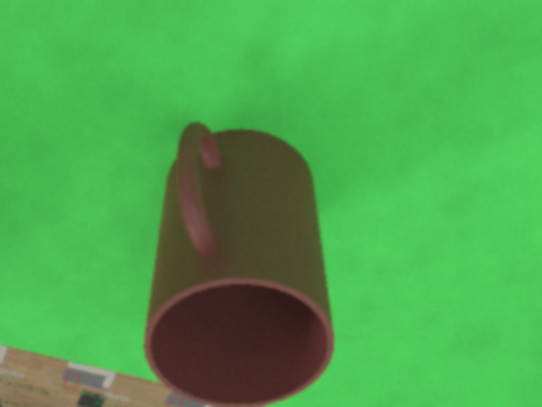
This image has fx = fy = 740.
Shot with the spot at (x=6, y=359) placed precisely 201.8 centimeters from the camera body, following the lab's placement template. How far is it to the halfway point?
100.9 centimeters
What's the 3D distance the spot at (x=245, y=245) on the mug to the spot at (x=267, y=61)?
11.3 centimeters
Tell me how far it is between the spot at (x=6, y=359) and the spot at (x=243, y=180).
180.3 centimeters
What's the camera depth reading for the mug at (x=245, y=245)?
36.3 centimeters
